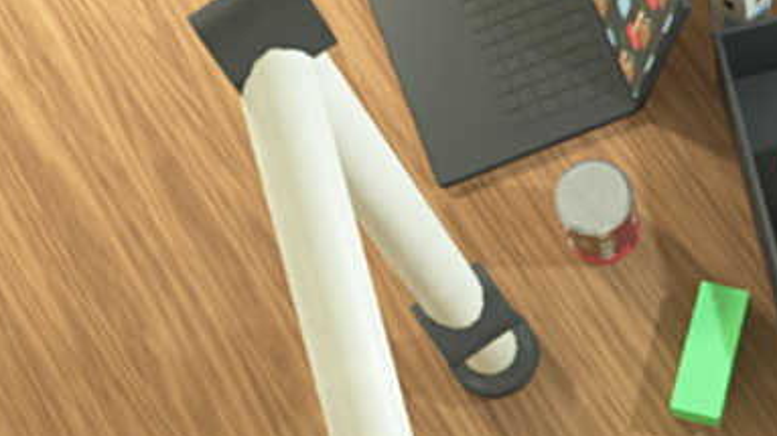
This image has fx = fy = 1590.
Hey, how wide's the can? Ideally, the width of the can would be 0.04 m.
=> 0.07 m
